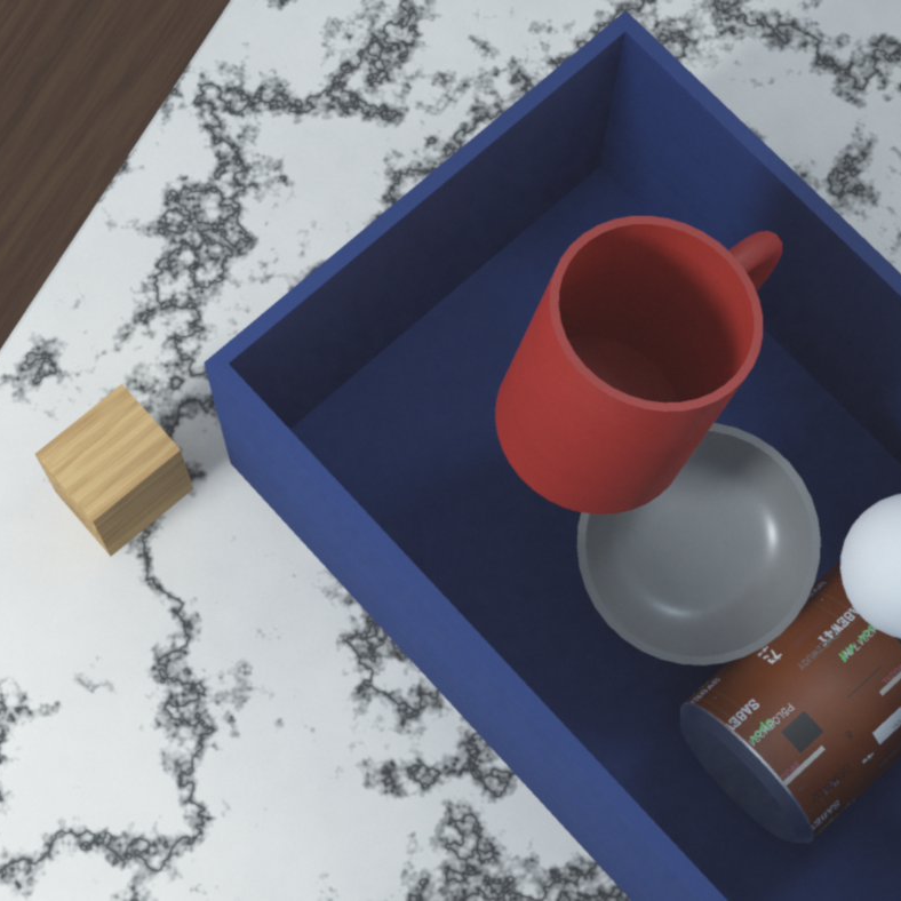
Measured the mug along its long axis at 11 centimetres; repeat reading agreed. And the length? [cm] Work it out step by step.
Real size = 11.0 cm (your figure)
So the length is 11.0 cm.
